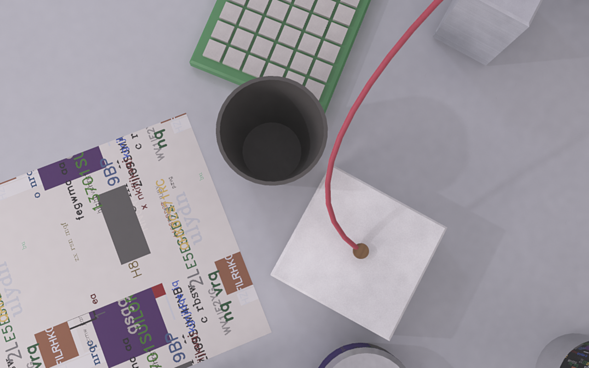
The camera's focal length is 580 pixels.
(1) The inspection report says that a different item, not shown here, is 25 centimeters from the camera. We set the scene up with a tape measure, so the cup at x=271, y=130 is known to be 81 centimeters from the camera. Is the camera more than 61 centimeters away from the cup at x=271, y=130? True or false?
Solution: True
